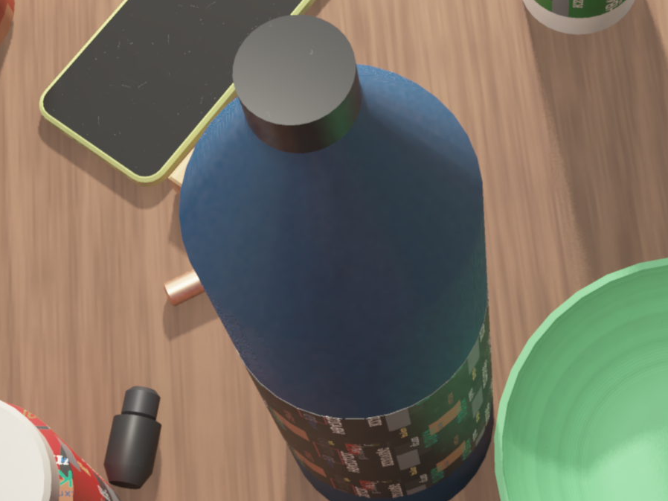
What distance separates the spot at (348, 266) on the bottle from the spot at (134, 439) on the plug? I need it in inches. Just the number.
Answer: 10.3
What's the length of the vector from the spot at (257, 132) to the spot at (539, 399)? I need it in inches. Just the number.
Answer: 11.3
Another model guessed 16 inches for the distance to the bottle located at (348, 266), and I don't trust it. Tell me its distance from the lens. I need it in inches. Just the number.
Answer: 16.4
